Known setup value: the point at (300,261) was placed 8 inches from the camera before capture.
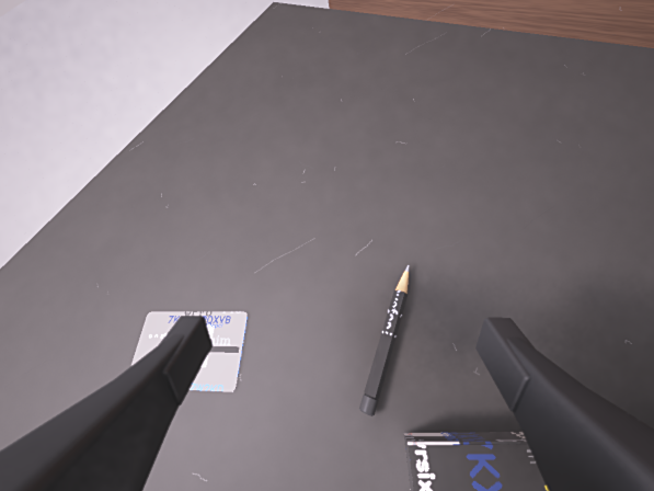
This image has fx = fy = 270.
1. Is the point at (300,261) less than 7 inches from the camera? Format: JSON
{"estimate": false}
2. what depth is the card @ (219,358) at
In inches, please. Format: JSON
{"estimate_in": 7}
